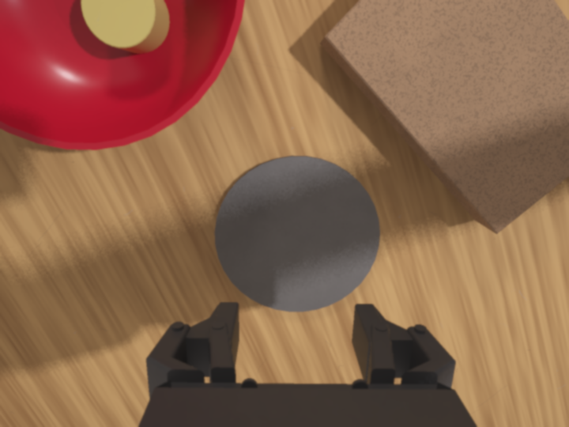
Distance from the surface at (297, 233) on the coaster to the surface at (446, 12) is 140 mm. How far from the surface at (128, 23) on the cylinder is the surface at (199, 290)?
159 mm

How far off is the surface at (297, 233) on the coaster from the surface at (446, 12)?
140 mm

